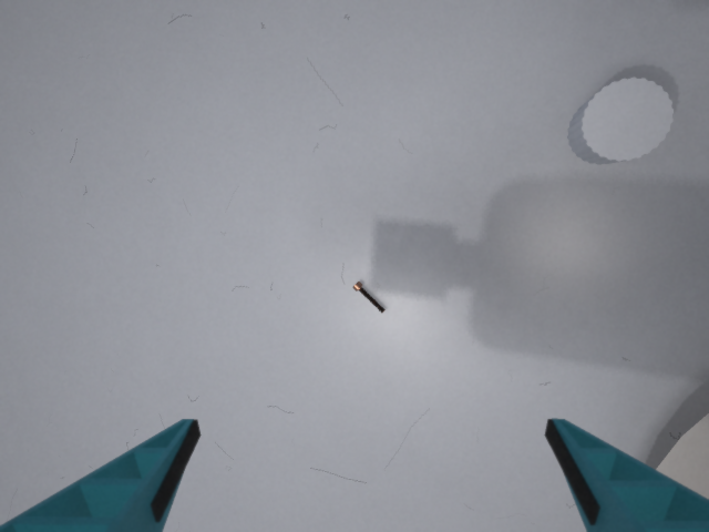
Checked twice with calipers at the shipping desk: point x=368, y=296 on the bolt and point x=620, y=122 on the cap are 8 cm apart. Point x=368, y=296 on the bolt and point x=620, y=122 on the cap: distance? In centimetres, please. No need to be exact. 8 cm
